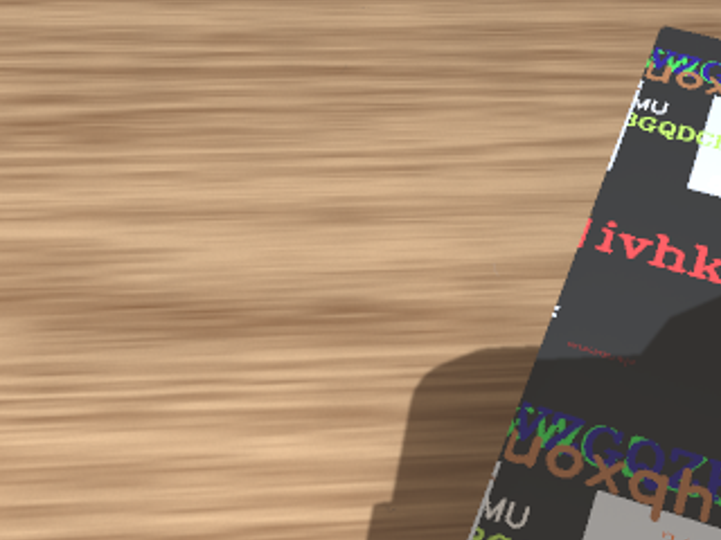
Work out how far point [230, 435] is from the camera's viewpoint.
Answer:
252 millimetres
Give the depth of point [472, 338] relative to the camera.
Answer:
270 millimetres
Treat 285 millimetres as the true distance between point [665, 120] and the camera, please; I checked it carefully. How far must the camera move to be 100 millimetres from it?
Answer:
185 millimetres
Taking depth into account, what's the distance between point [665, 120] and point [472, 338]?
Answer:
85 millimetres
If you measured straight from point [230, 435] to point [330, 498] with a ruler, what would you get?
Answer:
31 millimetres
